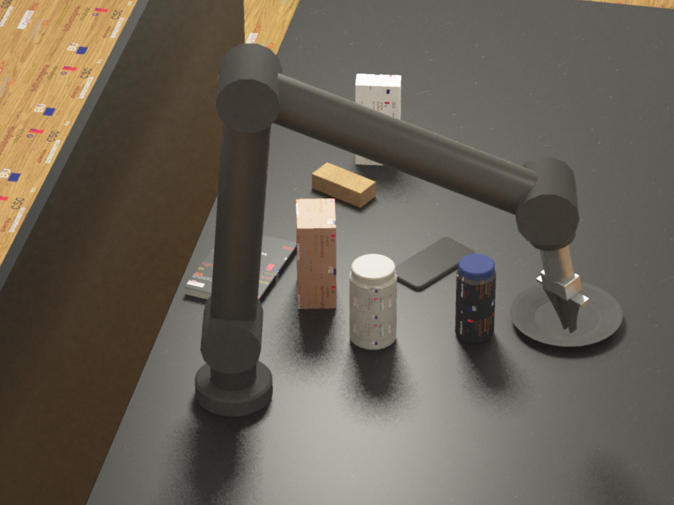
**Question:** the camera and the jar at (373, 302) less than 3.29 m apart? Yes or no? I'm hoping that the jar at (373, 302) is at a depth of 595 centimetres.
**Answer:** No.

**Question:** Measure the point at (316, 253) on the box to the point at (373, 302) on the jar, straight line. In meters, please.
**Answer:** 0.16 m.

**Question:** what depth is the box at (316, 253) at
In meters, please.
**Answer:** 4.83 m.

